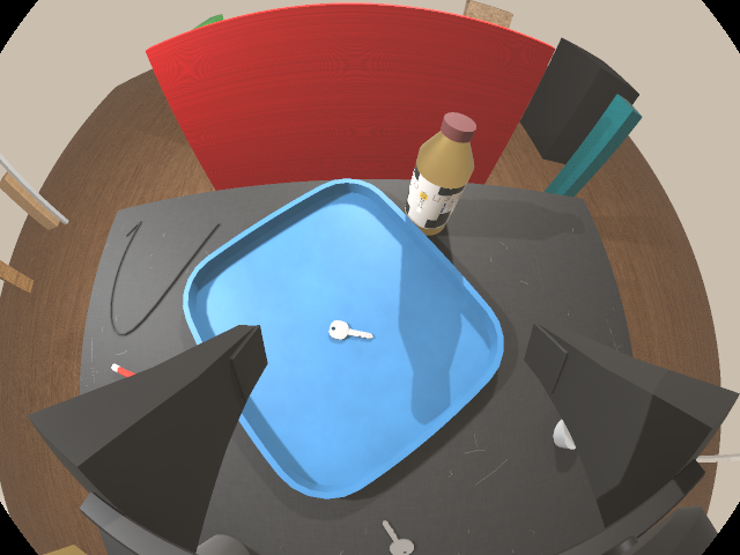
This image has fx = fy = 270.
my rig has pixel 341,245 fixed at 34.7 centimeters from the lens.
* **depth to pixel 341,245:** 34.7 centimeters
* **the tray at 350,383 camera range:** 28.3 centimeters
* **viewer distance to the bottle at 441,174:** 25.6 centimeters
